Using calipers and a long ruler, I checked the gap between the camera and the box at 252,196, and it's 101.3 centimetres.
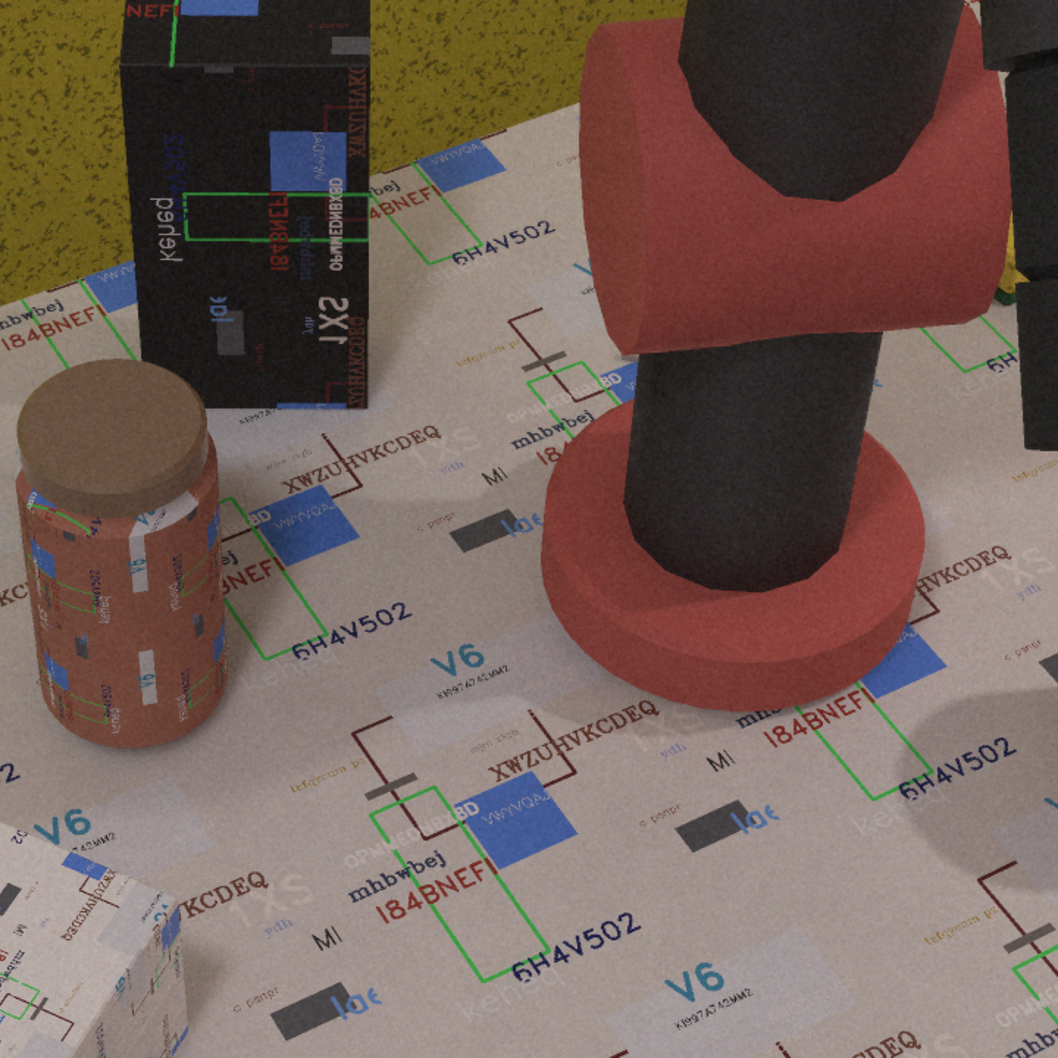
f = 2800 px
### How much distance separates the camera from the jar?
89.8 centimetres

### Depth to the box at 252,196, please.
101.3 centimetres

